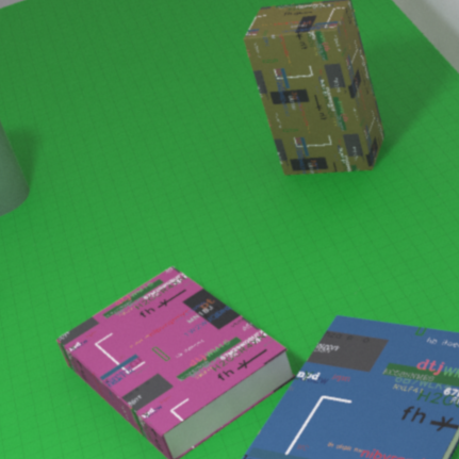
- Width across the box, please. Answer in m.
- 0.1 m
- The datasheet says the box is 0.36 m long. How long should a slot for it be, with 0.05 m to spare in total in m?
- 0.41 m
